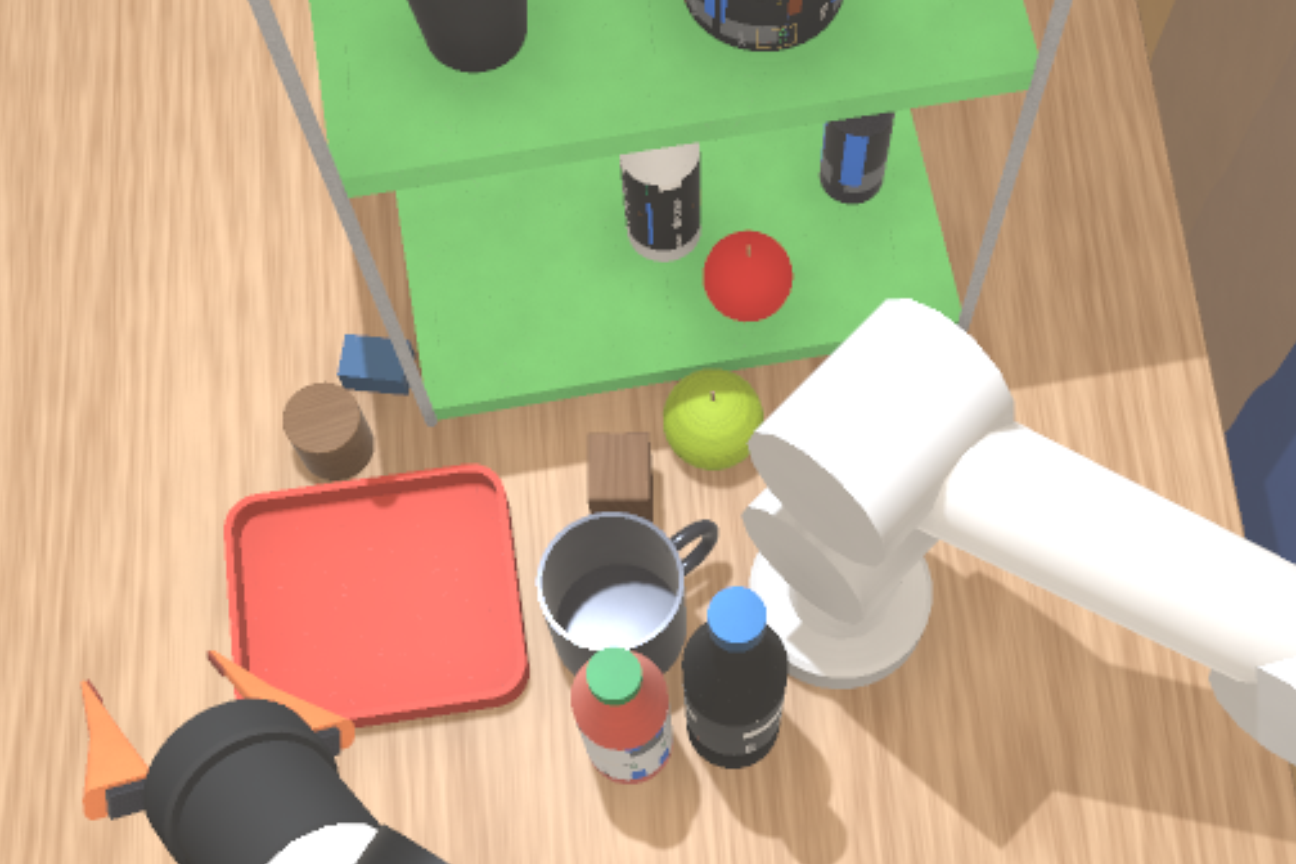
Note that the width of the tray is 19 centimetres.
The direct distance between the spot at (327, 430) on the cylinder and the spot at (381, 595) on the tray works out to 11 centimetres.
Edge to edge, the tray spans 19 centimetres.
